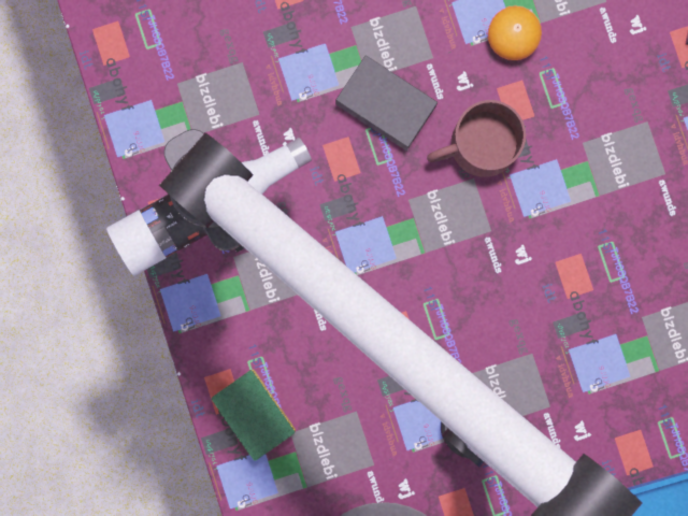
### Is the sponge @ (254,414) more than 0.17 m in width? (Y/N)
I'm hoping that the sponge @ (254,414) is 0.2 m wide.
N.

